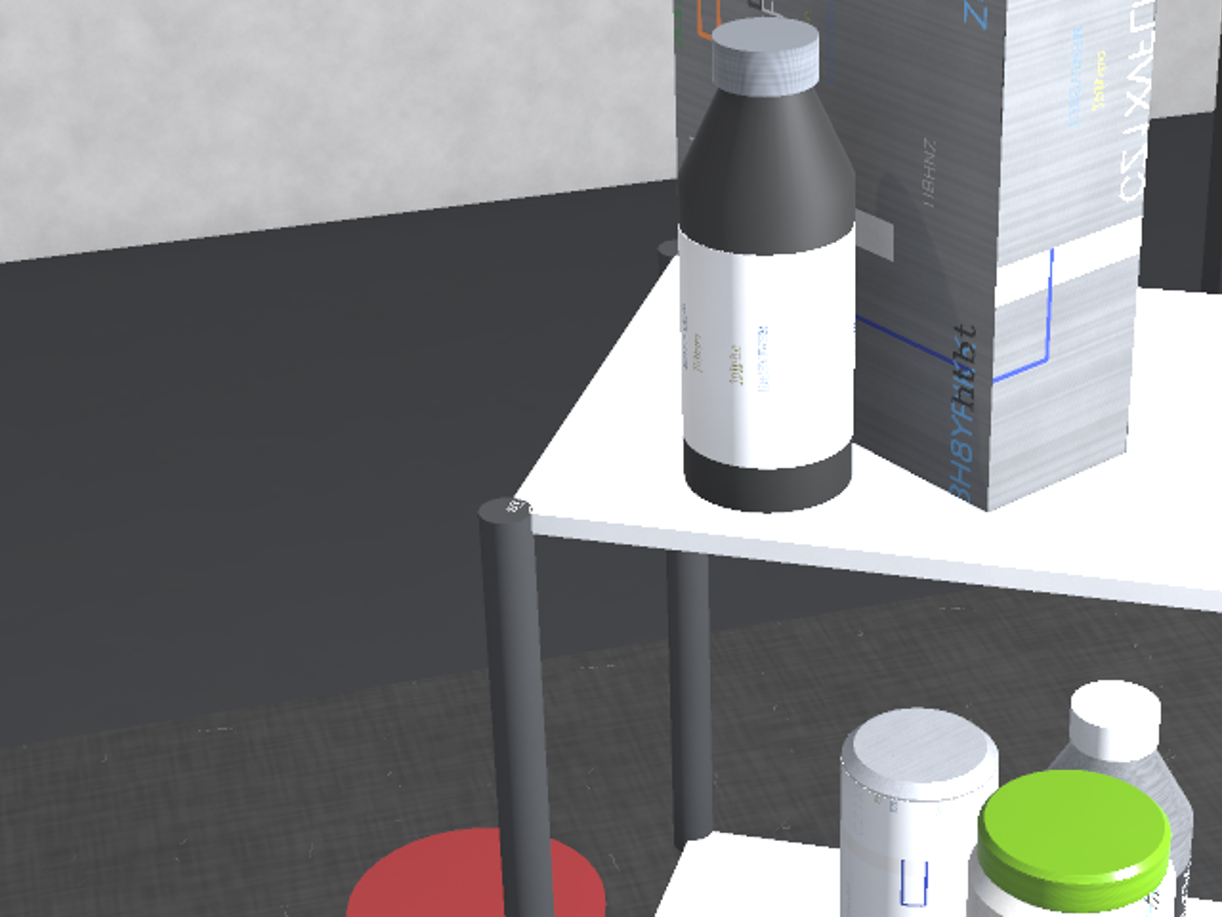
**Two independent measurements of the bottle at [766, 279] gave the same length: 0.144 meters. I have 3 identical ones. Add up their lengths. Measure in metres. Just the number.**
0.432

